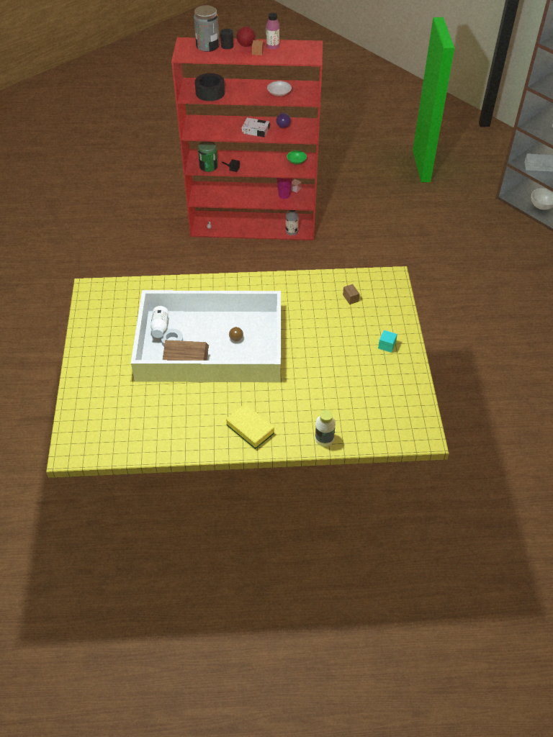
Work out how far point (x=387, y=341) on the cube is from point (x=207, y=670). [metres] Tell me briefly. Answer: Close to 1.06 m.
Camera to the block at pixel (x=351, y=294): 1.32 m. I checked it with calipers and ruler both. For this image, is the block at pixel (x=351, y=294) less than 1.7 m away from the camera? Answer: Yes.
